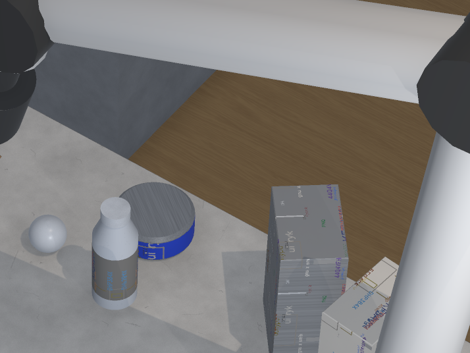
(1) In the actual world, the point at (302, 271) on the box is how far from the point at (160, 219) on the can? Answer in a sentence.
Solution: It's about 0.25 m.
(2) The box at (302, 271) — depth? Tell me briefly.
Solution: About 2.63 m from the camera.
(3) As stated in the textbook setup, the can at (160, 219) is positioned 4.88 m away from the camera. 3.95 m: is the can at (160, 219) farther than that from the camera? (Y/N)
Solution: Y
